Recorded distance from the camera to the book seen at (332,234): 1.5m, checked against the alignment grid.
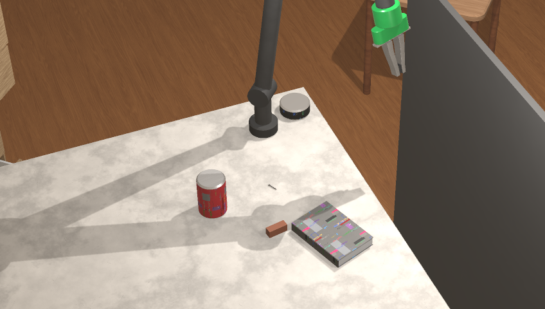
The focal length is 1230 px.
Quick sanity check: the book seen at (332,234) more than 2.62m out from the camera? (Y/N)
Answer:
N
